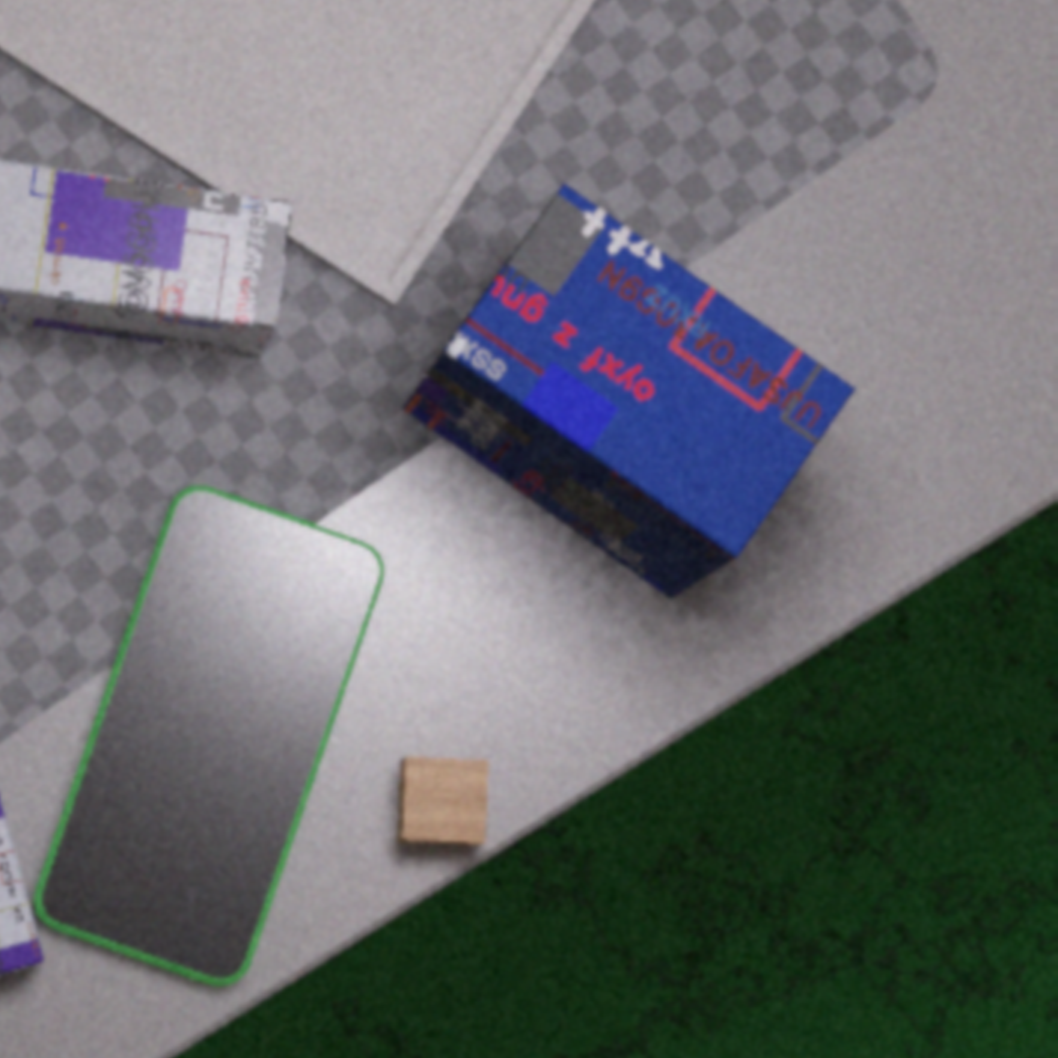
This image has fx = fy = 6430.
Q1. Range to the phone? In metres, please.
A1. 1.95

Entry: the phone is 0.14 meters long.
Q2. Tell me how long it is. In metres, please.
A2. 0.14

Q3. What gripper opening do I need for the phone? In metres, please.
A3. 0.07

